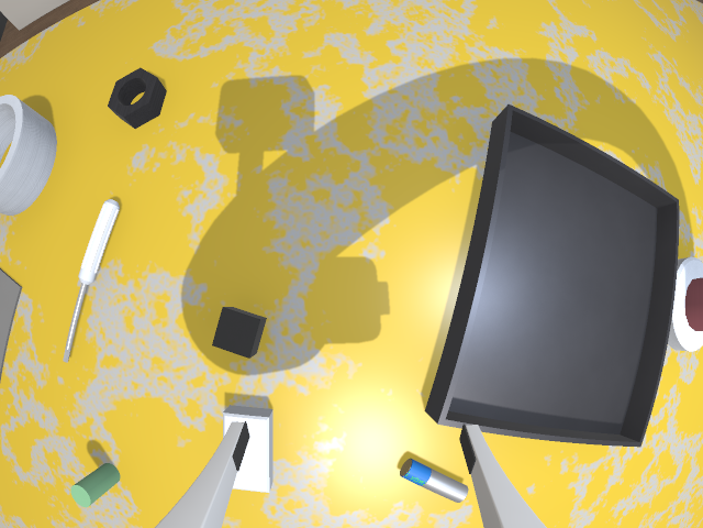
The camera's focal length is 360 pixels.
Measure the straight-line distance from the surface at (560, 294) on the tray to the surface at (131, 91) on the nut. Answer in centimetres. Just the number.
36.1
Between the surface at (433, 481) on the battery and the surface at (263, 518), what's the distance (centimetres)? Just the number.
12.1
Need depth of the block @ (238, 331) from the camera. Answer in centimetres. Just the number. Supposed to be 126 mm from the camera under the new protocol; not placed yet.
19.8
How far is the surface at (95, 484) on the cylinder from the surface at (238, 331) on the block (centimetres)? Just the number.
15.7
